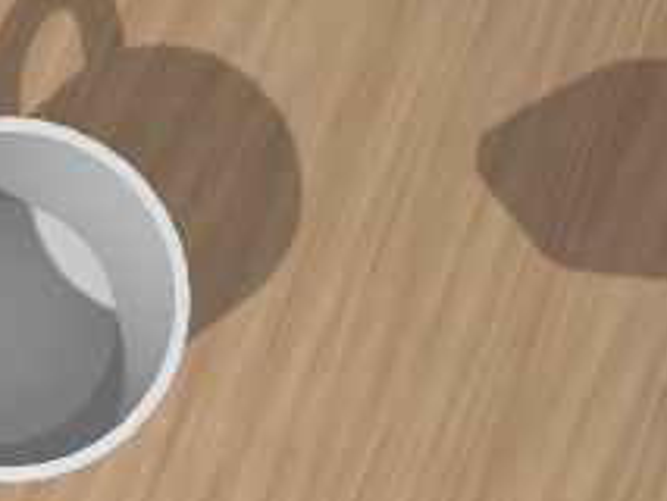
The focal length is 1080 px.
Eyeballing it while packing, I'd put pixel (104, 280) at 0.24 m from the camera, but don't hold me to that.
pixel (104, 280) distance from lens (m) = 0.3
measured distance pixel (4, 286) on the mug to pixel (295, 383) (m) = 0.09
